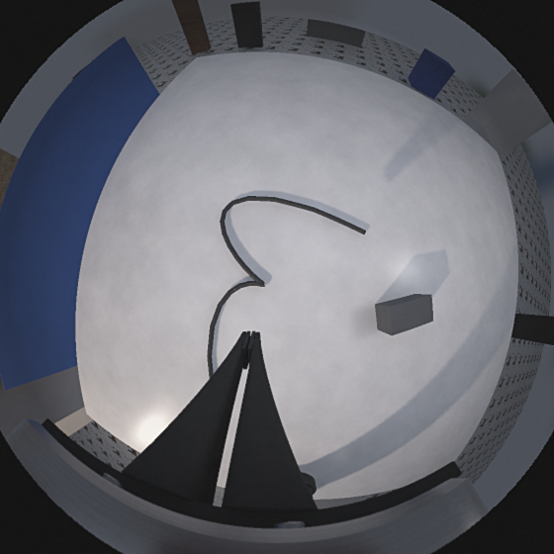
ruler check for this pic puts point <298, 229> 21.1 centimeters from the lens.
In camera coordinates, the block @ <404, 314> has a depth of 17.1 centimeters.
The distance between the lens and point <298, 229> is 21.1 centimeters.
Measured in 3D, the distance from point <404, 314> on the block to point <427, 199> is 17.8 centimeters.
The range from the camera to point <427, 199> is 21 centimeters.
